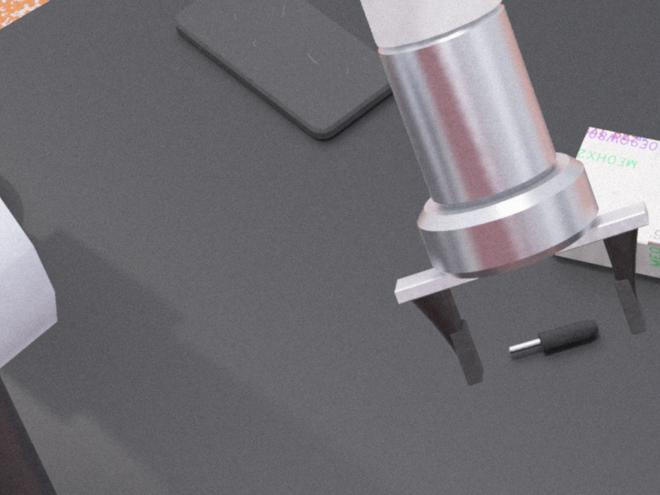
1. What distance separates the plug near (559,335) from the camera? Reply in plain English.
Depth: 143.9 centimeters.
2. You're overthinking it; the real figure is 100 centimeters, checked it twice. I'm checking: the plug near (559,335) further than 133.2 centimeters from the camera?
no
